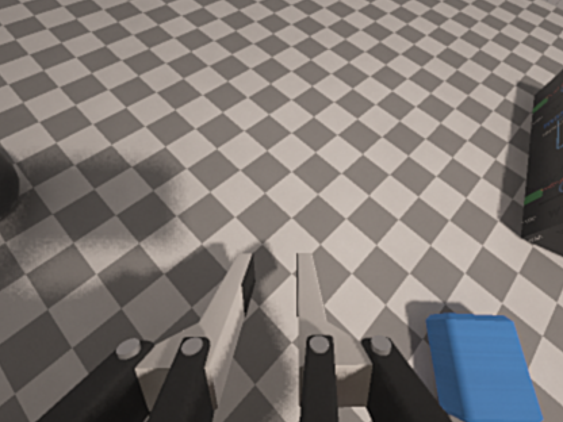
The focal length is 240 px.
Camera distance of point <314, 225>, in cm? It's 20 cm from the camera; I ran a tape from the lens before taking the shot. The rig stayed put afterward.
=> 20 cm
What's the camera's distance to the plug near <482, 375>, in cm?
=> 13 cm
